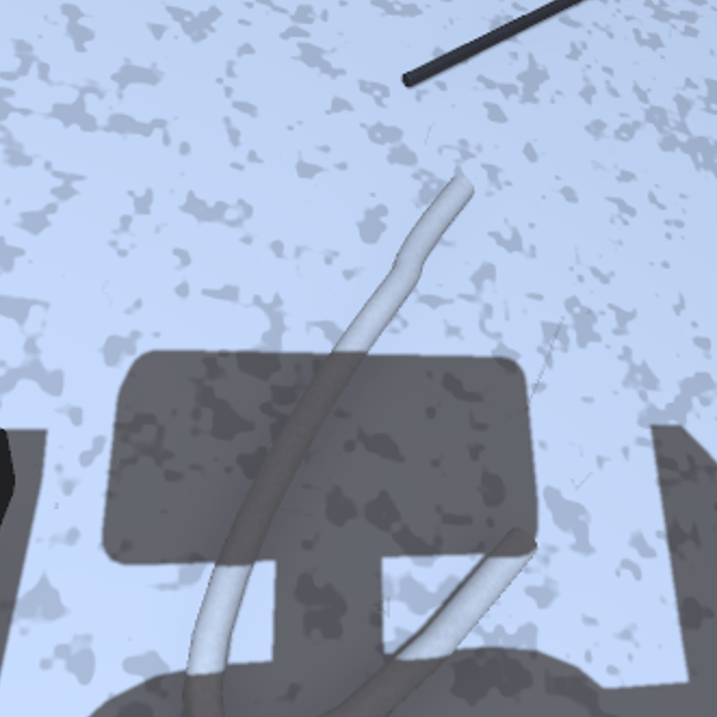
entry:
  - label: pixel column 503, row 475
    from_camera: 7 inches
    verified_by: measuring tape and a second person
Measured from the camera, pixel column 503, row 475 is 7 inches away.
